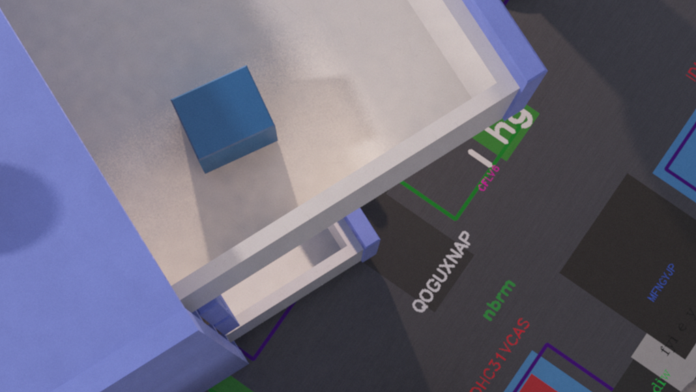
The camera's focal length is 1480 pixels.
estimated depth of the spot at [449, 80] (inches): 30.9
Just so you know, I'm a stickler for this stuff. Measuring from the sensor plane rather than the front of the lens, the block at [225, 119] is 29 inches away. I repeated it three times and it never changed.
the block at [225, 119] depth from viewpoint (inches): 29
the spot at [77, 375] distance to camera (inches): 25.8
